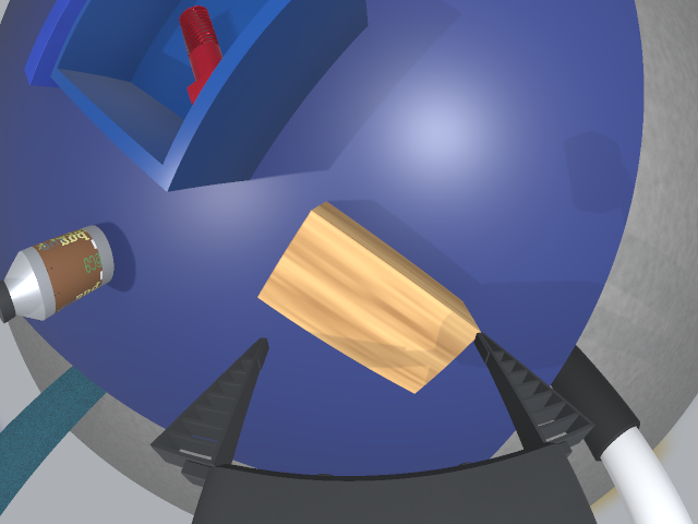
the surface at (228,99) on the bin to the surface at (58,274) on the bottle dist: 19.7 centimeters.
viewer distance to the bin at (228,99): 8 centimeters.
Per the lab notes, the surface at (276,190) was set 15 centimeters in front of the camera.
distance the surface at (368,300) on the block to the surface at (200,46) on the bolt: 16.3 centimeters.
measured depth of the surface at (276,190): 15 centimeters.
